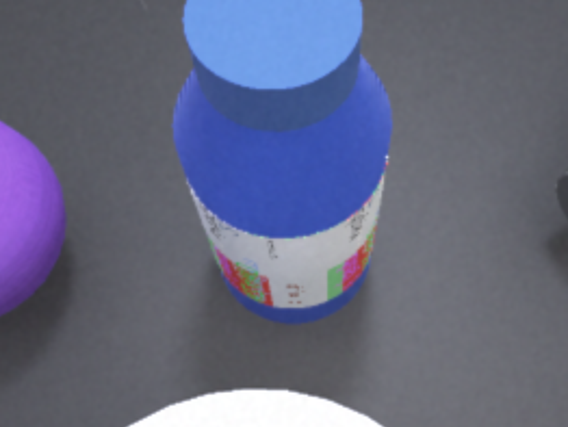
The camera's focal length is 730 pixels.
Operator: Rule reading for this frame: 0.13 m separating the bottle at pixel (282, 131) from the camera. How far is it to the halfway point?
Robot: That would be 0.065 m.
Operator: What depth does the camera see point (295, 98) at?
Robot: The depth is 0.121 m.
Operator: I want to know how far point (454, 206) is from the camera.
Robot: 0.225 m.
